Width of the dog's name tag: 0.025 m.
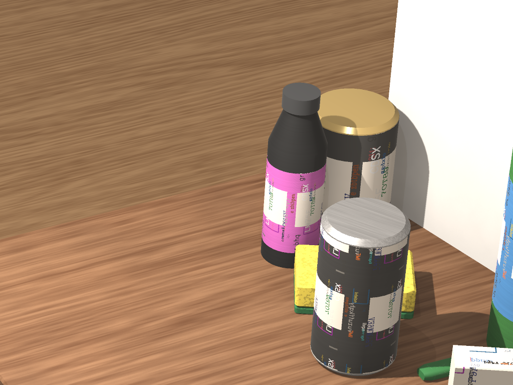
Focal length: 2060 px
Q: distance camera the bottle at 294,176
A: The camera is 1.62 m from the bottle at 294,176.
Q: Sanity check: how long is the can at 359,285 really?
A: My estimate is 0.13 m.
